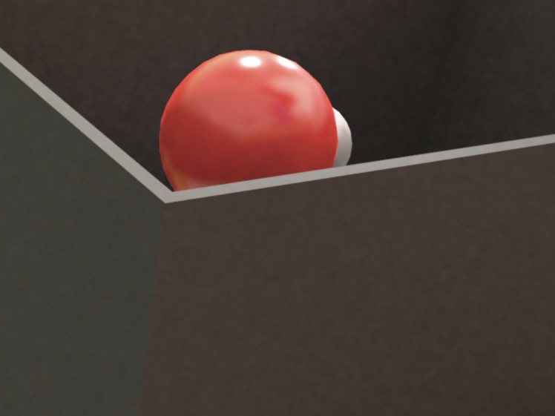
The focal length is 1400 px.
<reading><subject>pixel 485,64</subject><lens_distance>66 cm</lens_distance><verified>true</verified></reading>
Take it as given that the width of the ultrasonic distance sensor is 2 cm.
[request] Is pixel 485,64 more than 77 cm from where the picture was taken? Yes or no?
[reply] no
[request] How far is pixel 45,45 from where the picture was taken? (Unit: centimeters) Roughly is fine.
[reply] about 55 cm
